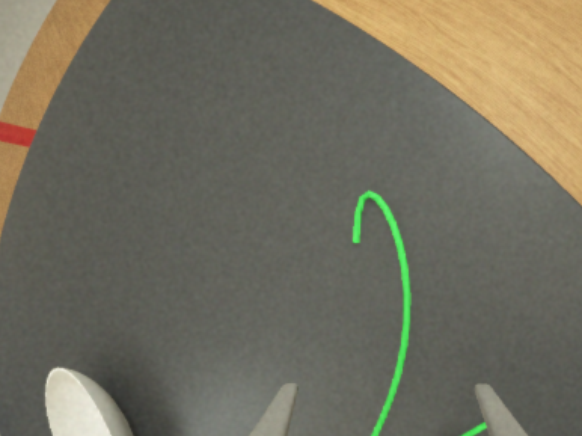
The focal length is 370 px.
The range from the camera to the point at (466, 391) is 19 centimeters.
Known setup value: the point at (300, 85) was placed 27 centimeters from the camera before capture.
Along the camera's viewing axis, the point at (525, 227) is 18 centimeters out.
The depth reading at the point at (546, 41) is 92 centimeters.
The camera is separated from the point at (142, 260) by 34 centimeters.
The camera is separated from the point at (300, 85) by 27 centimeters.
